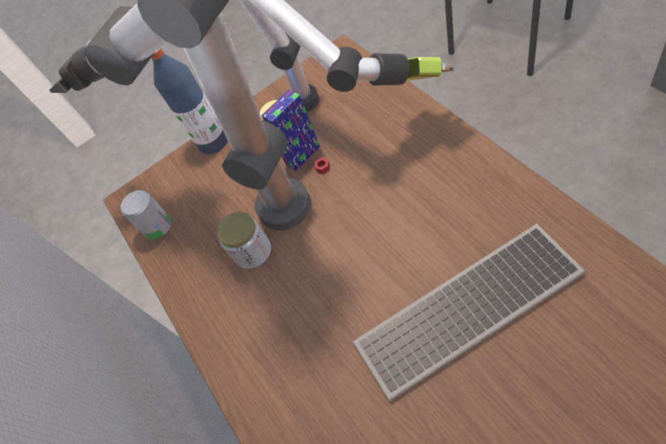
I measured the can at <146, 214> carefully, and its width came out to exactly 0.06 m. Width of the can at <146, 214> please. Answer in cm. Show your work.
True span = 6.0 cm (as stated)
There's nothing to calculate: the width is 6.0 cm.
